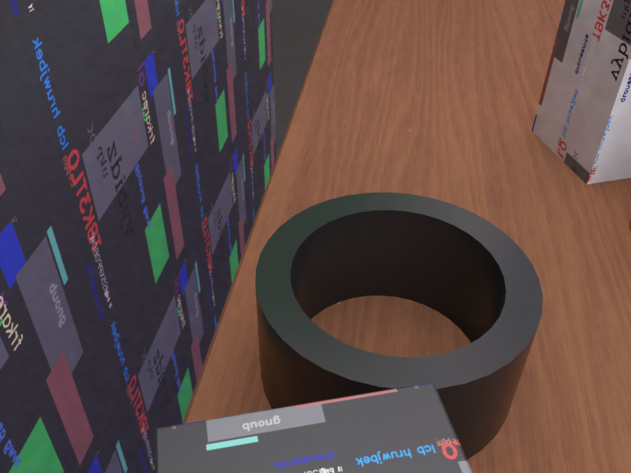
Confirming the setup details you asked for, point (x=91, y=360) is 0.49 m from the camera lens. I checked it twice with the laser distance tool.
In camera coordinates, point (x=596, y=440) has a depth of 0.176 m.
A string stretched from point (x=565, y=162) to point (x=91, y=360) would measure 0.372 m.
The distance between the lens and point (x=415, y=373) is 0.147 m.
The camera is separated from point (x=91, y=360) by 0.49 m.
